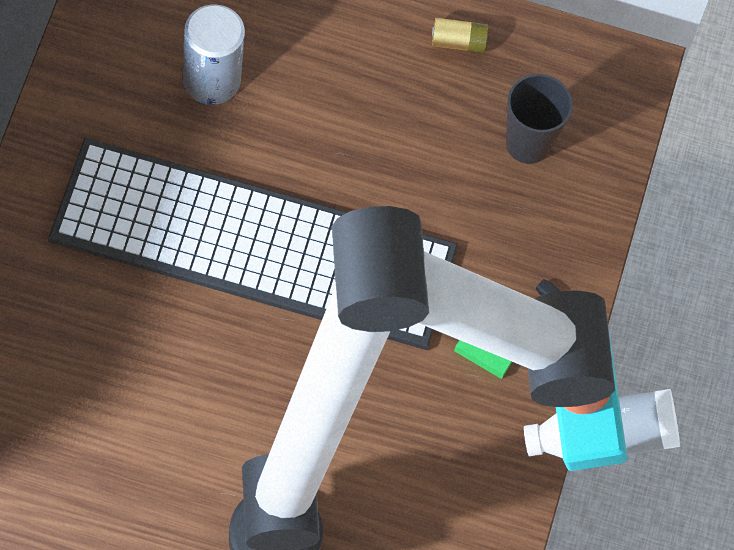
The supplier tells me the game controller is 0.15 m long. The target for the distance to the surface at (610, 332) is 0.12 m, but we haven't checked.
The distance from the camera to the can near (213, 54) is 3.03 m.
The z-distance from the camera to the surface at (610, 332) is 4.04 m.
